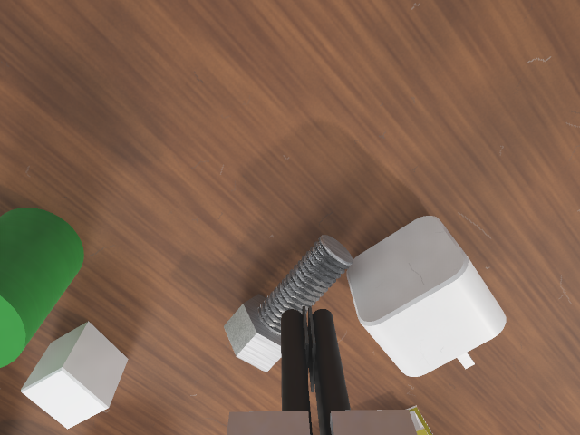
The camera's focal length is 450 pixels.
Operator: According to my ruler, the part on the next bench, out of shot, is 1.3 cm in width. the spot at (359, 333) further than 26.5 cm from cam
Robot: No
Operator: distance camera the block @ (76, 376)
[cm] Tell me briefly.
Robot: The z-distance from the camera to the block @ (76, 376) is 17.2 cm.
